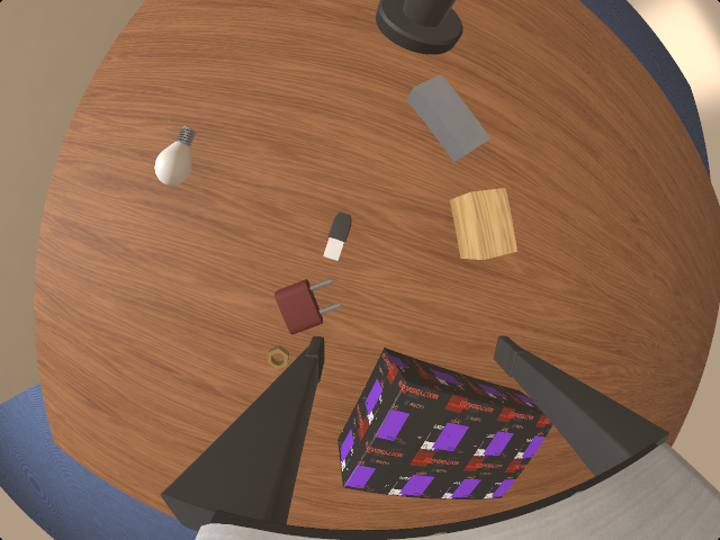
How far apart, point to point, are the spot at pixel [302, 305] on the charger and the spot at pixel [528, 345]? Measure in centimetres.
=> 22.9 cm
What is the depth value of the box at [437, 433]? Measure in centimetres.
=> 16.8 cm
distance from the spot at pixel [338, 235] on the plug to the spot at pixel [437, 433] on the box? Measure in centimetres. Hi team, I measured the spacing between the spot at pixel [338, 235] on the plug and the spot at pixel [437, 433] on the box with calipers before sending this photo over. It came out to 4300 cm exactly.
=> I think there's been a mix-up: it looks like 16.1 cm, not 4300 cm.
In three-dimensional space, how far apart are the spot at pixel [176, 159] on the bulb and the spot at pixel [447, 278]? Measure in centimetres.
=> 23.9 cm
